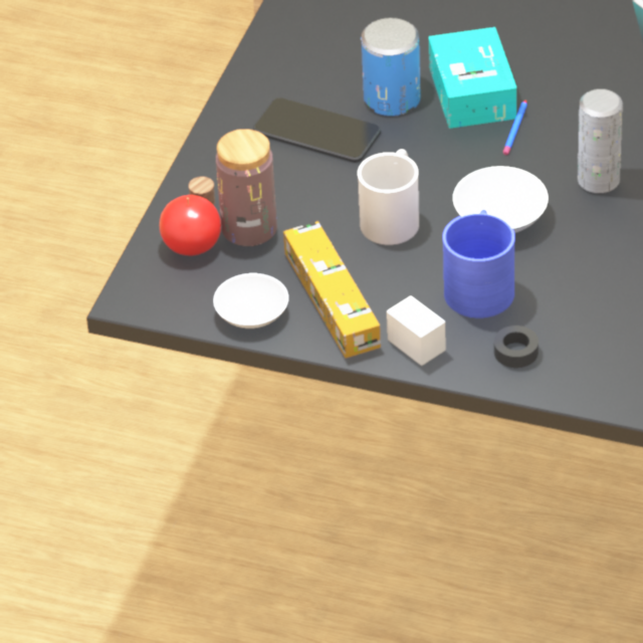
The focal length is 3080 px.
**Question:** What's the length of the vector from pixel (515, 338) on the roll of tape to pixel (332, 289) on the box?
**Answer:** 0.23 m

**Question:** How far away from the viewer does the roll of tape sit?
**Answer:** 3.7 m

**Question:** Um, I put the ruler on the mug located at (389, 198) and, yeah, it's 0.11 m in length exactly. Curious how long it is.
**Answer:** 0.11 m

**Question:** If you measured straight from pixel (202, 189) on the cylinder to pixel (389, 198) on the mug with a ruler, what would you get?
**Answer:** 0.24 m

